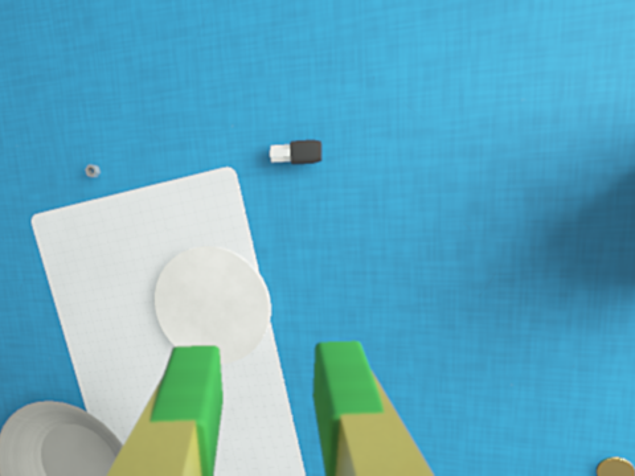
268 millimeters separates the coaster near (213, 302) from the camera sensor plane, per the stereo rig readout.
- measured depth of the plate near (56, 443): 307 millimeters
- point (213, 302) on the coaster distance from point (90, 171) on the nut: 138 millimeters
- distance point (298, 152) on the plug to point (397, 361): 159 millimeters
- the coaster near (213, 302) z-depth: 268 millimeters
